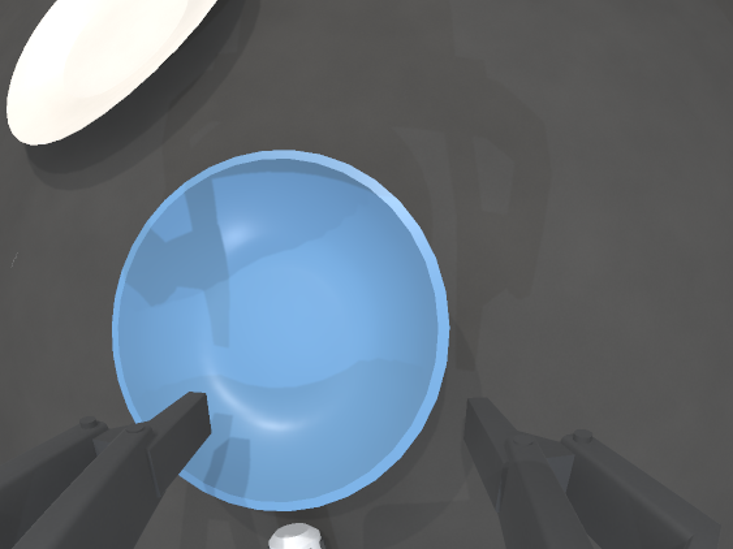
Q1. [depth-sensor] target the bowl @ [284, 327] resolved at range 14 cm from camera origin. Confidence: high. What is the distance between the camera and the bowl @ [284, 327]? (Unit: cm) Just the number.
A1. 14

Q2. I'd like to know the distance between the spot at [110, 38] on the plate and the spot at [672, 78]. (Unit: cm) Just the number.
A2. 30.9

